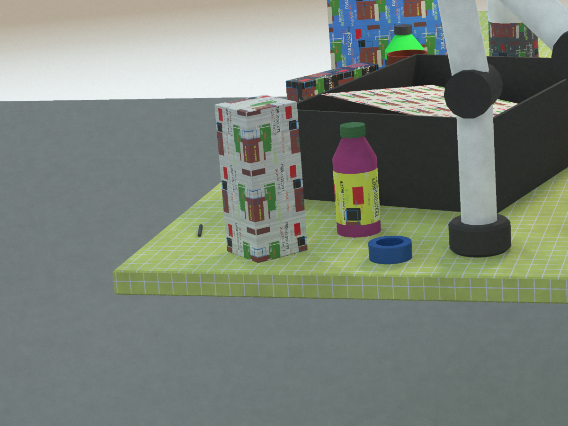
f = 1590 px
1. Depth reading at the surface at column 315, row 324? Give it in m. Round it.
About 4.1 m.
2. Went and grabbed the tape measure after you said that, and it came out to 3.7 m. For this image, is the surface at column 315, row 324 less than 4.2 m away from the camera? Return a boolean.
True
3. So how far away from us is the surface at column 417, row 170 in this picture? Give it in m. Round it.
About 1.8 m.
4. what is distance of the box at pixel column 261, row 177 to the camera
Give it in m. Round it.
About 1.7 m.
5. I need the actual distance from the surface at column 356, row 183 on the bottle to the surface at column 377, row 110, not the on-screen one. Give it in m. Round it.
About 0.4 m.
